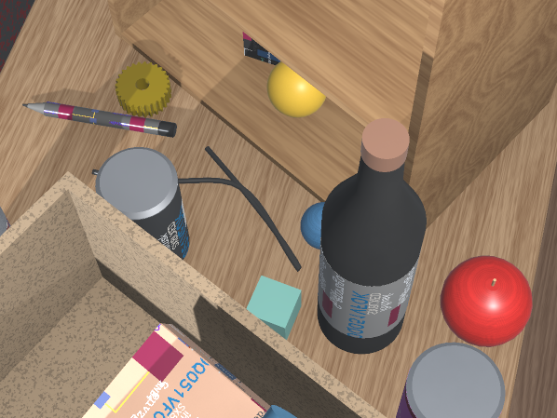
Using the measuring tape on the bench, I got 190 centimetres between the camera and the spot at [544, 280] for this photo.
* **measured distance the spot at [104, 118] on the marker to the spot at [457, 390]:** 42.8 centimetres.
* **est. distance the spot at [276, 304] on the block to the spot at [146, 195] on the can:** 14.5 centimetres.
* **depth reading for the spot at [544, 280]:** 190 centimetres.
